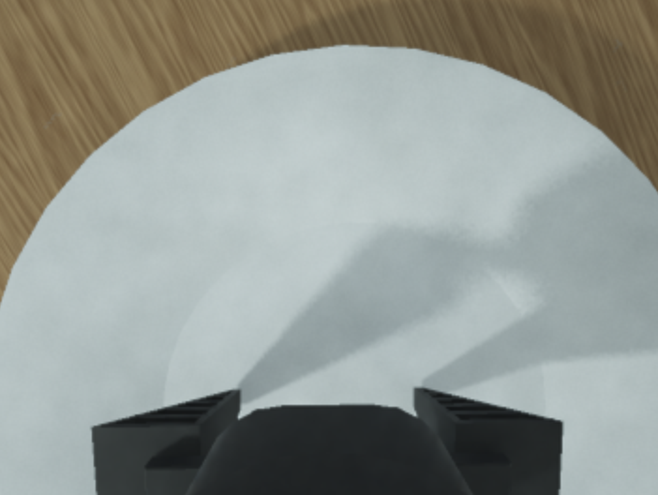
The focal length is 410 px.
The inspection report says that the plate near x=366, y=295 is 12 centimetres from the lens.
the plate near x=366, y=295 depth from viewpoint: 12 centimetres.
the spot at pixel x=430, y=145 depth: 11.3 centimetres.
